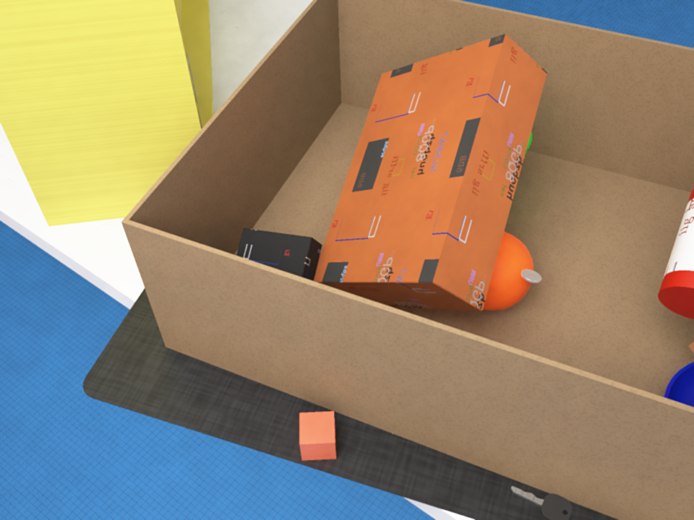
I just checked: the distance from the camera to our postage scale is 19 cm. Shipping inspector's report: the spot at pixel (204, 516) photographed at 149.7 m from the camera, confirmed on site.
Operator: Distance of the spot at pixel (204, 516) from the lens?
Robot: It looks closer to 149.7 cm, so I'd double-check that 149.7 m.
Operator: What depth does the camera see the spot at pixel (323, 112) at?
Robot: I'd estimate 89.9 cm.
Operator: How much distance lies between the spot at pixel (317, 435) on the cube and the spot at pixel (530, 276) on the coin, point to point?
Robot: 23.4 cm
